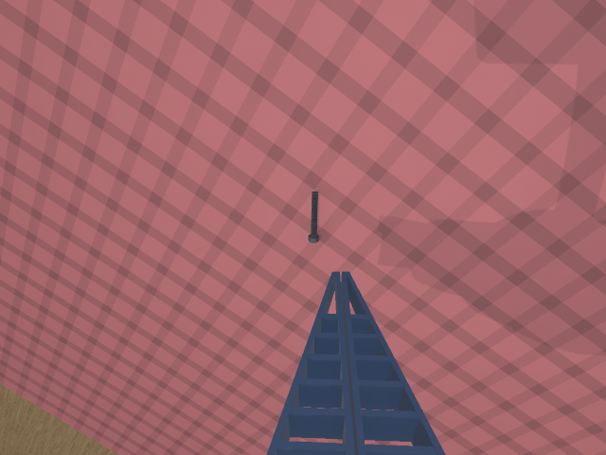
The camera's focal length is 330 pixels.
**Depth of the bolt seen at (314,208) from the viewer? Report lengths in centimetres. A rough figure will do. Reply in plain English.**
Around 20 cm.

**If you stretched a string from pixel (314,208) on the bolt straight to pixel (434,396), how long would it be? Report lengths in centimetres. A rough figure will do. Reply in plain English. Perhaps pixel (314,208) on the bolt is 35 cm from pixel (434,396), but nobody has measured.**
Around 18 cm, point to point.

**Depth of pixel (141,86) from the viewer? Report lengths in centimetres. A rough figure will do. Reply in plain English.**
The depth is 19 cm.

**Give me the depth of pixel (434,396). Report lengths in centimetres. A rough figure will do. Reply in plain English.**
25 cm.

